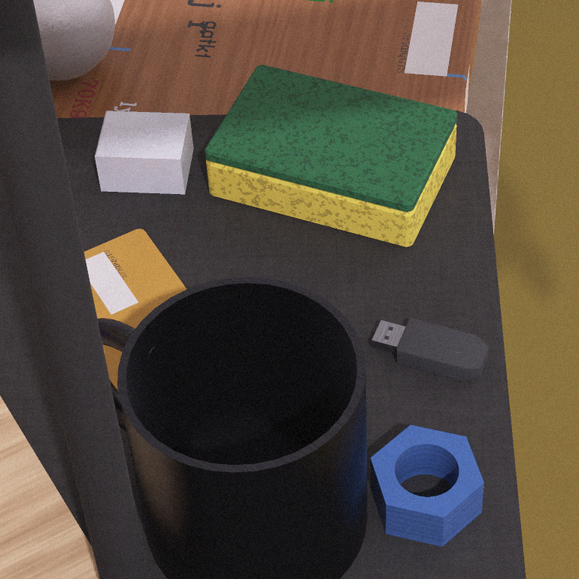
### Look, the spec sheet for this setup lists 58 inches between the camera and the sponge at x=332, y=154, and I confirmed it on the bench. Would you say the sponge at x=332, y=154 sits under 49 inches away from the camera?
Nope

